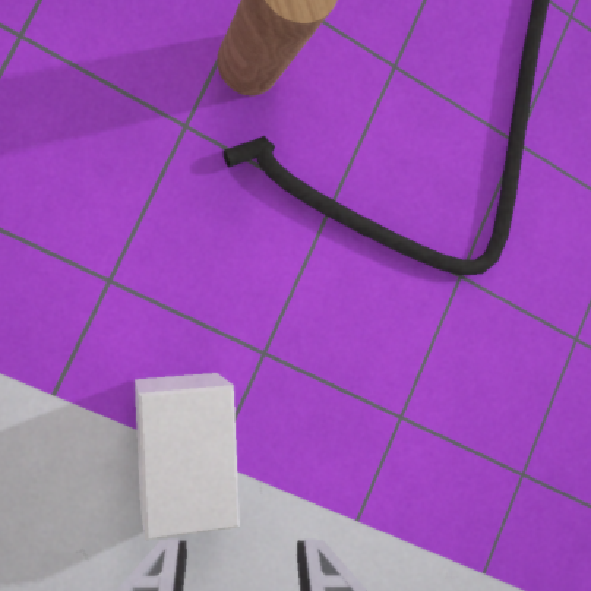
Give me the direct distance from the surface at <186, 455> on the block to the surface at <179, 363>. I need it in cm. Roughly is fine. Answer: Somewhere around 4 centimetres.
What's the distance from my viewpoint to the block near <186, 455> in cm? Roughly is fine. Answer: It's roughly 16 centimetres from the lens.
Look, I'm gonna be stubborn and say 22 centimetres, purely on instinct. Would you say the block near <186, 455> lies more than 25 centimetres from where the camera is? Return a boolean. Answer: False
